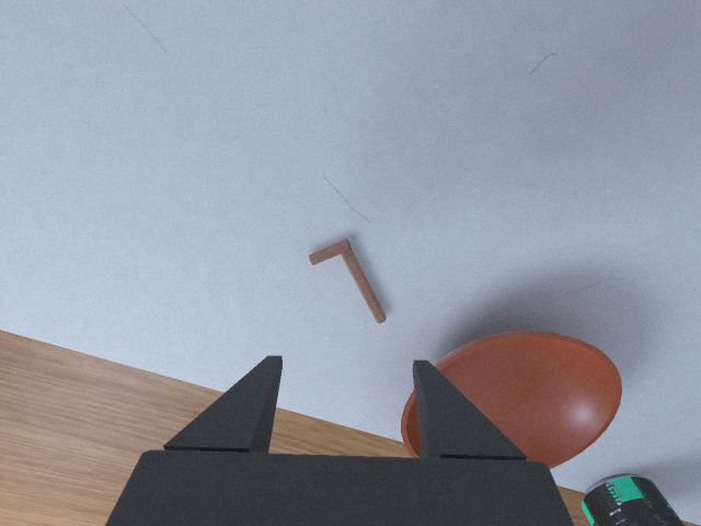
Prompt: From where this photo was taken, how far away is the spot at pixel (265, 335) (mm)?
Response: 200 mm

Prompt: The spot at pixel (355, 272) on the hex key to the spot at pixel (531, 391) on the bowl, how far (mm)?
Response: 134 mm

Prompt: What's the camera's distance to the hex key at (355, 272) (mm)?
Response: 177 mm

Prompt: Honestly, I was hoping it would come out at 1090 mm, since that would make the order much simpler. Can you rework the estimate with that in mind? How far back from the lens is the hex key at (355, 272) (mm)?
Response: 177 mm

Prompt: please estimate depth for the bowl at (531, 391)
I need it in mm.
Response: 222 mm

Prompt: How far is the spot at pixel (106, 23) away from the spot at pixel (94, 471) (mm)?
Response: 267 mm

